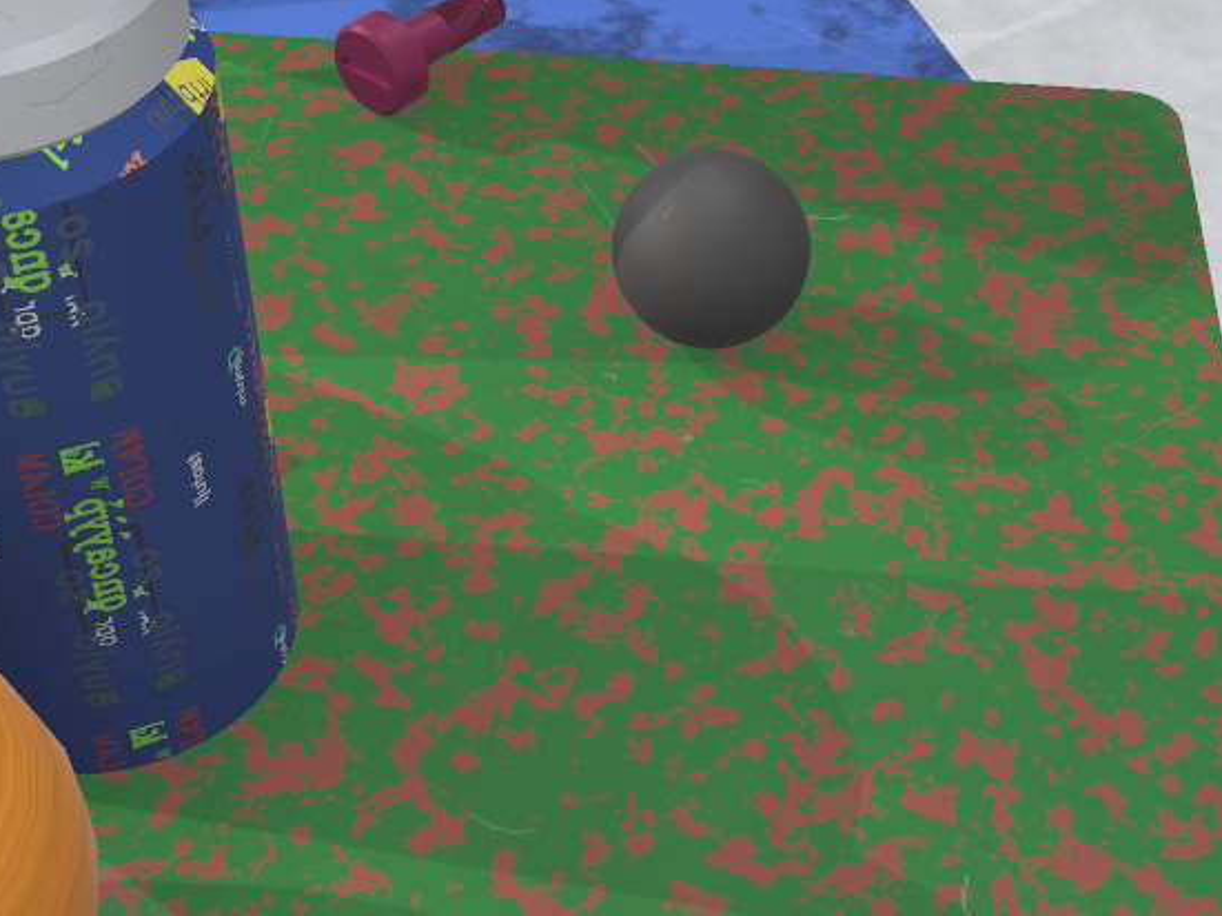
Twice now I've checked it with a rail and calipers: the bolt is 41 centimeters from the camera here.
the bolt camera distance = 41 centimeters
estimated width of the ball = 3.5 centimeters
